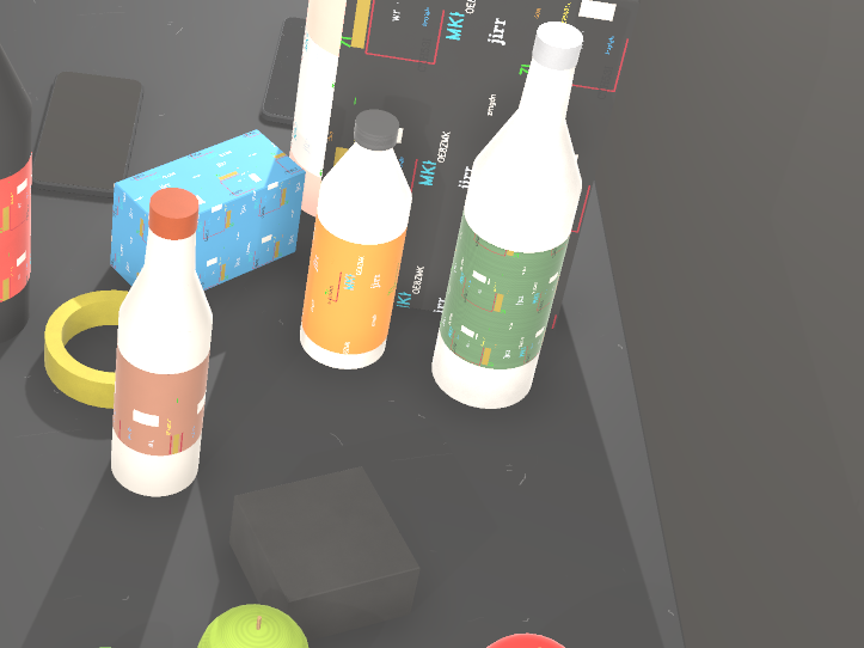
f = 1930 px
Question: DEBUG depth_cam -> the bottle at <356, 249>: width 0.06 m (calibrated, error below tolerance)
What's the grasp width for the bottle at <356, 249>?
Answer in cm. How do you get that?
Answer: Real size = 6.0 cm (as stated)
No estimate is needed, so the answer is 6.0 cm.
